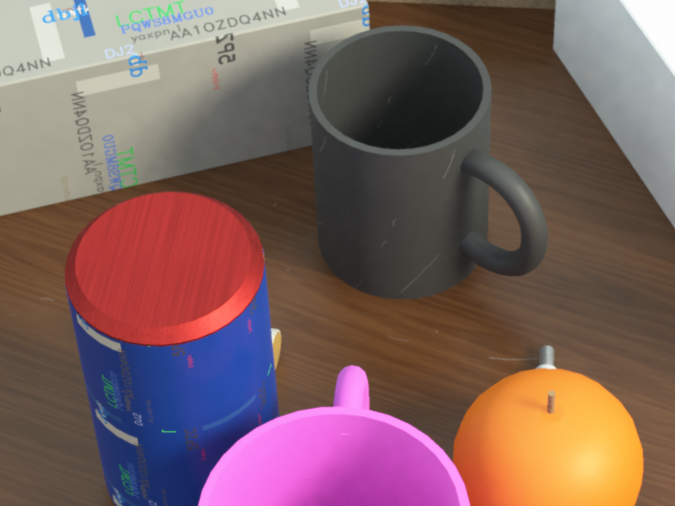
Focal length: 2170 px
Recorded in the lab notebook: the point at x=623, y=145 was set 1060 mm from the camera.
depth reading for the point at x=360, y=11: 1014 mm
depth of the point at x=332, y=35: 1021 mm
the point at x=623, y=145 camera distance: 1060 mm
